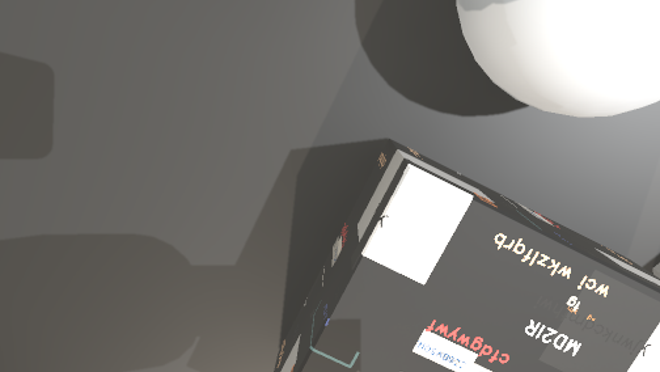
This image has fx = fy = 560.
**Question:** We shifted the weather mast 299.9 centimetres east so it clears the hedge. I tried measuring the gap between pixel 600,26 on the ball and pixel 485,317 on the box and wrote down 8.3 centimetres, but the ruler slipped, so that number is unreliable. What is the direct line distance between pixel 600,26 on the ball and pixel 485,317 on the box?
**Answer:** 6.9 centimetres.

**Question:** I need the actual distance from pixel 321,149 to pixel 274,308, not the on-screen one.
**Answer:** 5.7 centimetres.

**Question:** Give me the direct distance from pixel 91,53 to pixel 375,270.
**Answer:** 11.4 centimetres.

